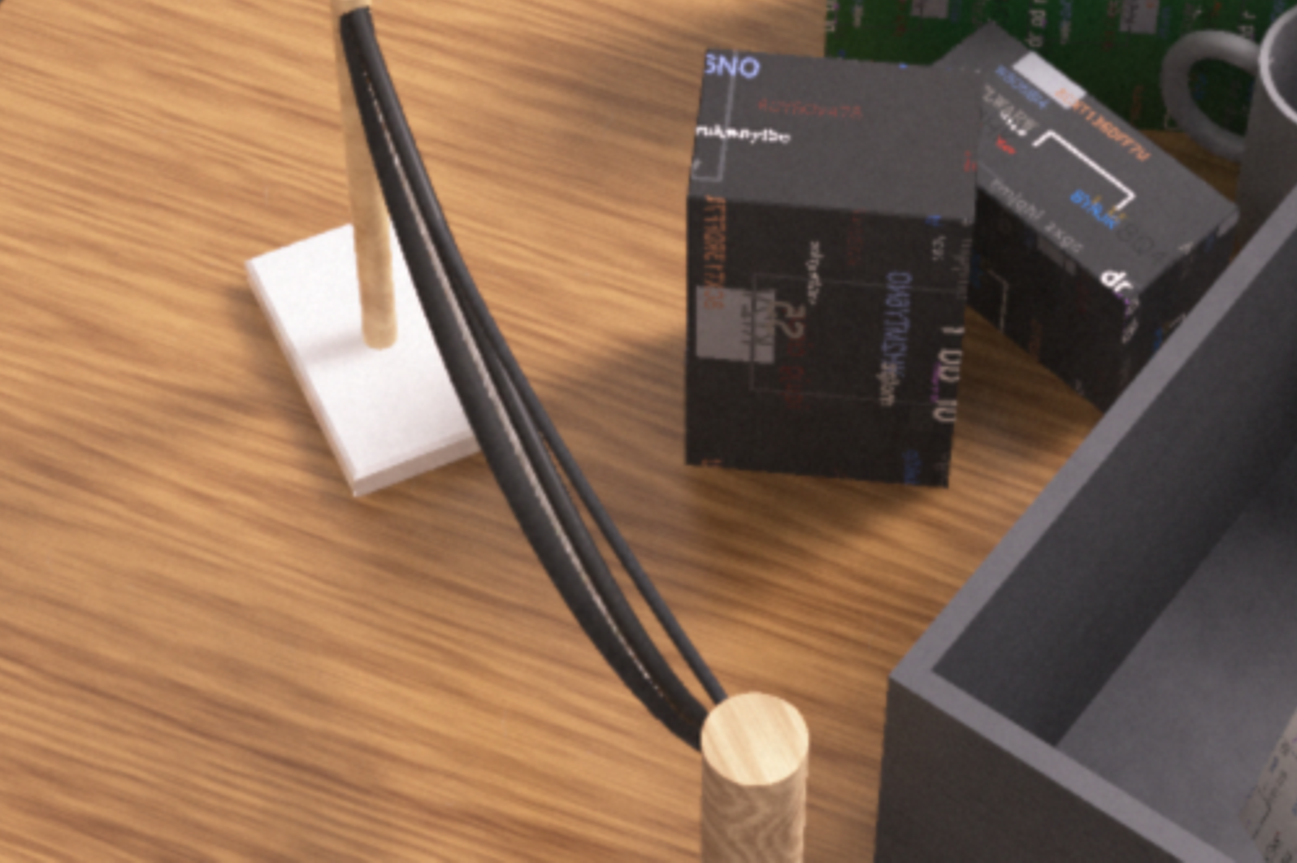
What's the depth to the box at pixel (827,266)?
roughly 1.39 metres
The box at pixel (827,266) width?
roughly 0.09 metres
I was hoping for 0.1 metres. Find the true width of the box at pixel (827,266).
roughly 0.09 metres
